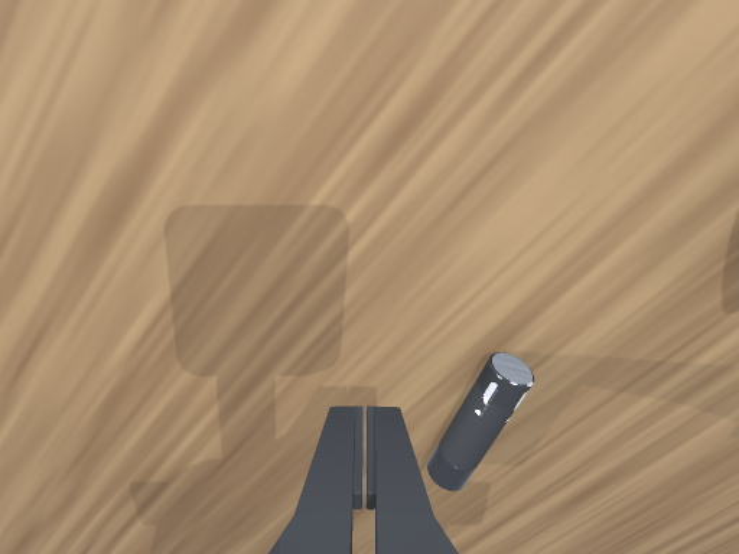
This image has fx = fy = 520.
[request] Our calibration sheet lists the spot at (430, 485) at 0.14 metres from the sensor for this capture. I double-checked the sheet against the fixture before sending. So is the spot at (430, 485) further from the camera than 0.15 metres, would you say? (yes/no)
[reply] no
